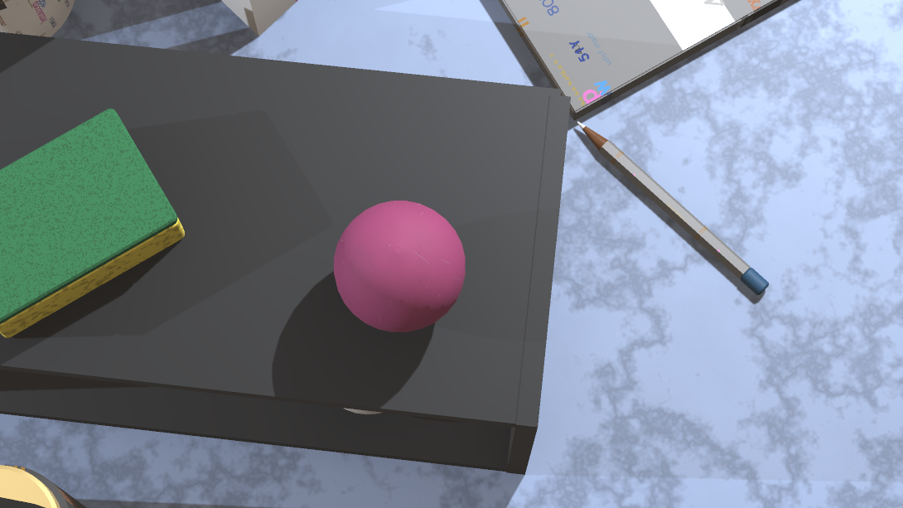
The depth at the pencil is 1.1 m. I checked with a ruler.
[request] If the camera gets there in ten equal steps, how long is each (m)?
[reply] 0.11 meters
